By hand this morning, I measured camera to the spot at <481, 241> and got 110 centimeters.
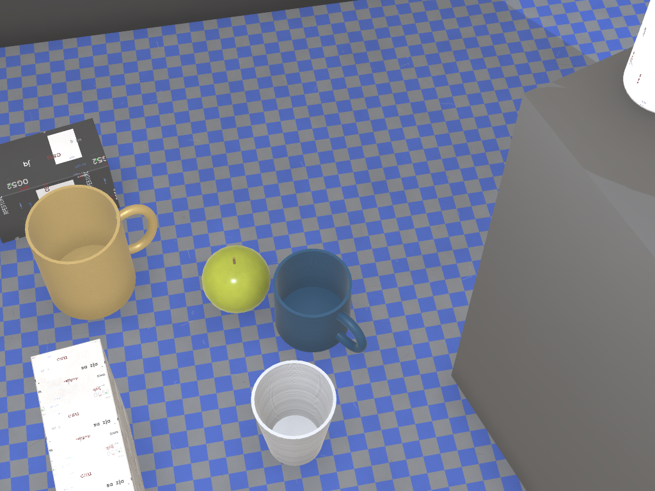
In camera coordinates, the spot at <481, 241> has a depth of 110 centimeters.
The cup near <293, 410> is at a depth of 99.2 centimeters.
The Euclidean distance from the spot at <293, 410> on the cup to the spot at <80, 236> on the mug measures 27 centimeters.
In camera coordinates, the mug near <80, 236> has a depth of 107.2 centimeters.
